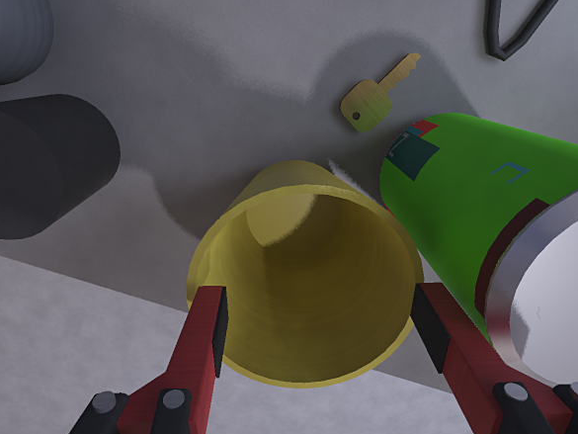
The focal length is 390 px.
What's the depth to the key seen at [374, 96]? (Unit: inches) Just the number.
7.6
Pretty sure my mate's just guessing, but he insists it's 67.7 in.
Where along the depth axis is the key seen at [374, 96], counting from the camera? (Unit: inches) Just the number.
7.6
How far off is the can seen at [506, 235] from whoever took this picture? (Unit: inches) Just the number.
4
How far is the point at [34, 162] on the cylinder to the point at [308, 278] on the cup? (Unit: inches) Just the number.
5.3
